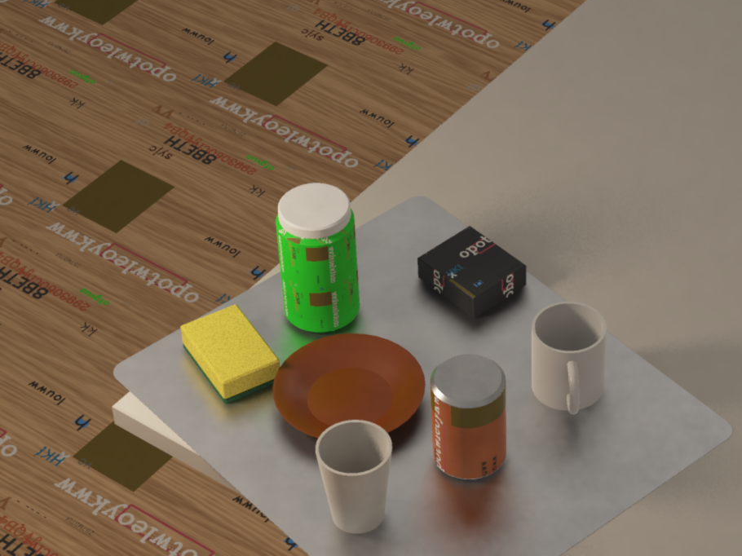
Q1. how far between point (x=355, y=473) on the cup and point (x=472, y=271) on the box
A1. About 37 centimetres.

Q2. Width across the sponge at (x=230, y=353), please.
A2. About 7 centimetres.

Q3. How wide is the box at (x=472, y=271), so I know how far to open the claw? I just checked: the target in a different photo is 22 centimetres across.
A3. Close to 10 centimetres.

